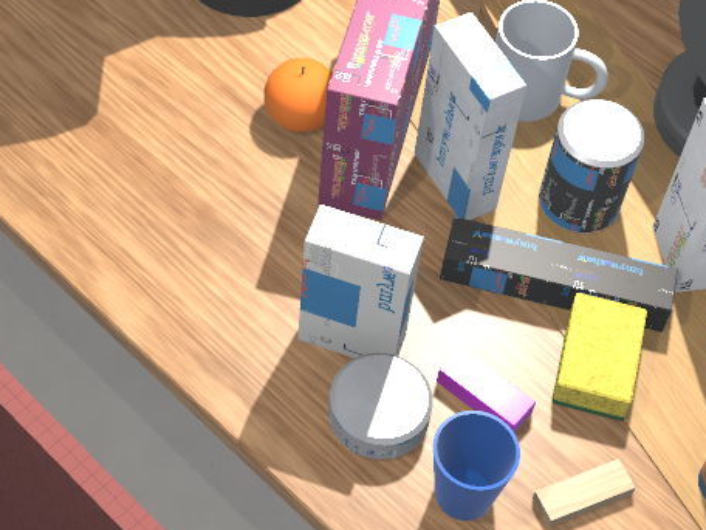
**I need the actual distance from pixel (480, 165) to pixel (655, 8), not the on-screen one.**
35 centimetres

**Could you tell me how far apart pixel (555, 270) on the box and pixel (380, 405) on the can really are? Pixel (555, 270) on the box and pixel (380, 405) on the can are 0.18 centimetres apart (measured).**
About 20 centimetres, going by the photo. Is 0.18 centimetres a typo?

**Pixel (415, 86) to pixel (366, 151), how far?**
13 centimetres

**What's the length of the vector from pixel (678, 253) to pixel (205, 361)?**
42 centimetres

